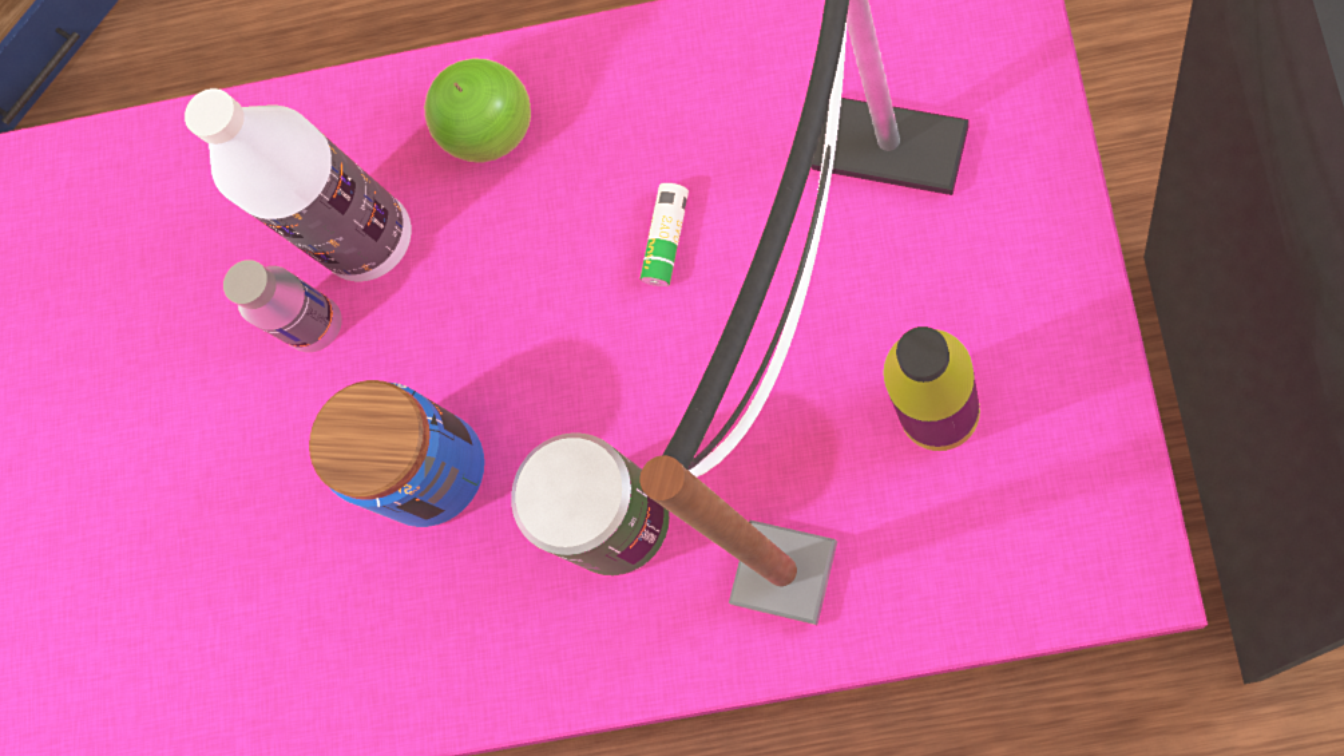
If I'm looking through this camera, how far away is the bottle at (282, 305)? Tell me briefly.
That's 102.1 centimetres.

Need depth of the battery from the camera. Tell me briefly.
106.4 centimetres.

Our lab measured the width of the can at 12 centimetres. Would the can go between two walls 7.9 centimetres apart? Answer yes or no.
No

